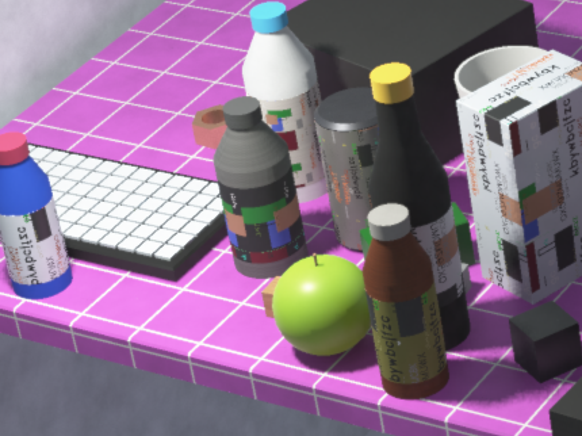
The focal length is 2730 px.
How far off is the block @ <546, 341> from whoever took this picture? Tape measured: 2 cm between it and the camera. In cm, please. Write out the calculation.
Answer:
2 cm can't be right, so I'll go by the picture.
Real span ≈ 5.5 cm
Edge pixels: (515, 354), (579, 328)
Span in pixels = √((579 − 515)² + (354 − 328)²) = 69 px
Depth = focal length × real span ÷ span in pixels = 2730 × 5.5 ÷ 69 = 217.6 cm
